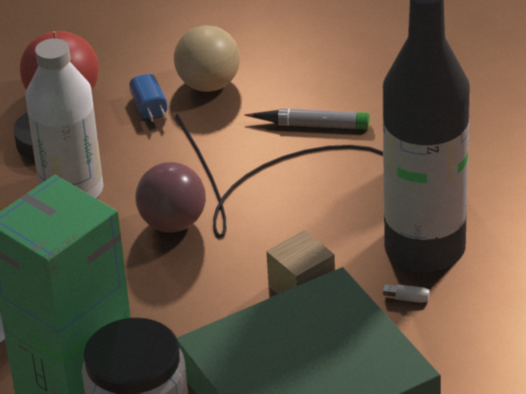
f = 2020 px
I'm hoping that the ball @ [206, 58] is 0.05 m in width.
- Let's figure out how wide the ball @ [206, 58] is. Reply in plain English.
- 0.07 m, roughly.
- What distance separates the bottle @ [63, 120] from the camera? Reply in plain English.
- Around 1.84 m.
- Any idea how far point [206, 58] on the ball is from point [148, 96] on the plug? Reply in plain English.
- They're about 0.07 m apart.
